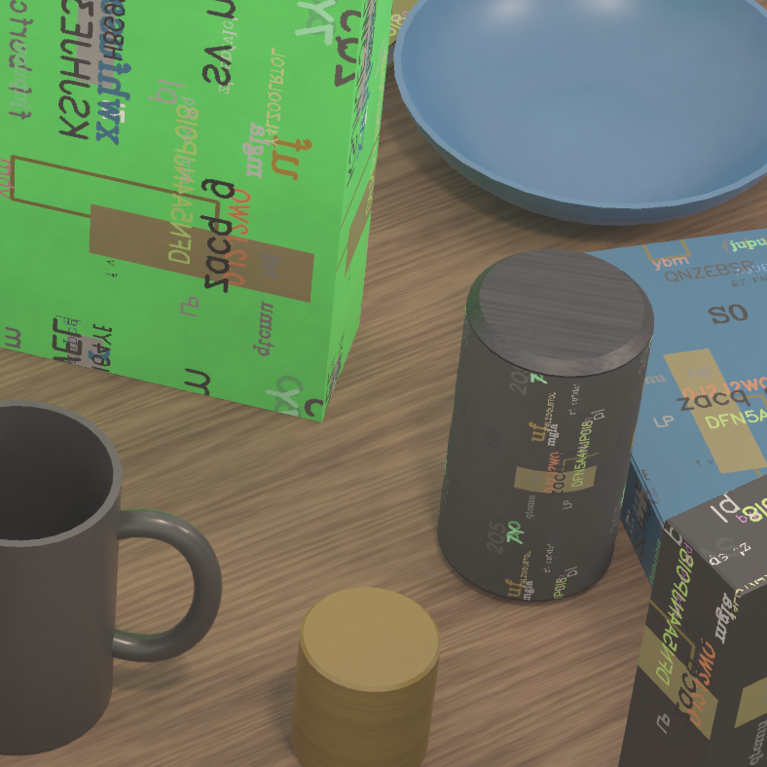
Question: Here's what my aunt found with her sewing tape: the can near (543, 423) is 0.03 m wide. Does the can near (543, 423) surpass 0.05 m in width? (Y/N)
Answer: N

